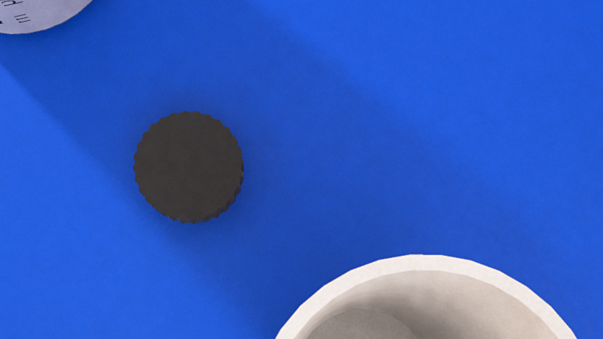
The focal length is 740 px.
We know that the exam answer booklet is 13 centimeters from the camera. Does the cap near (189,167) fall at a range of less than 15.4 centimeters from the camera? no
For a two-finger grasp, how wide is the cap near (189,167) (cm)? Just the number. 3.3
